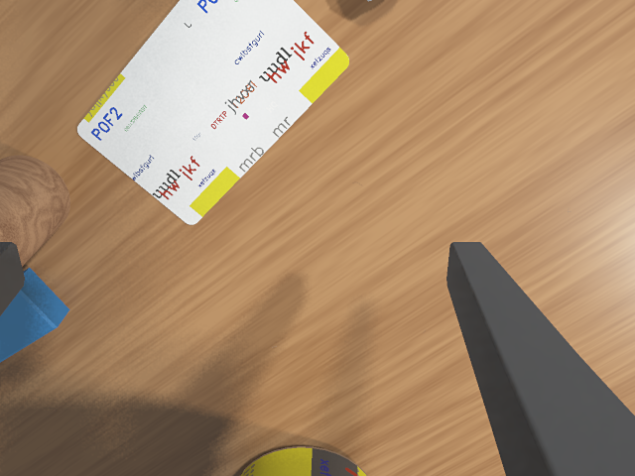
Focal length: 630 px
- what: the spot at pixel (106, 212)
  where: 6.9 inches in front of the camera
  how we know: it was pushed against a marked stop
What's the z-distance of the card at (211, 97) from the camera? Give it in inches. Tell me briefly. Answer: The camera is 6.3 inches from the card at (211, 97).
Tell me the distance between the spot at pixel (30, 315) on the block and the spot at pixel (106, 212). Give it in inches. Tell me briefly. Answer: Straight line: 1.4 inches.
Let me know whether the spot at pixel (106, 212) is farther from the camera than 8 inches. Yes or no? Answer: No.
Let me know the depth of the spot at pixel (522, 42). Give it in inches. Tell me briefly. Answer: The depth is 6 inches.
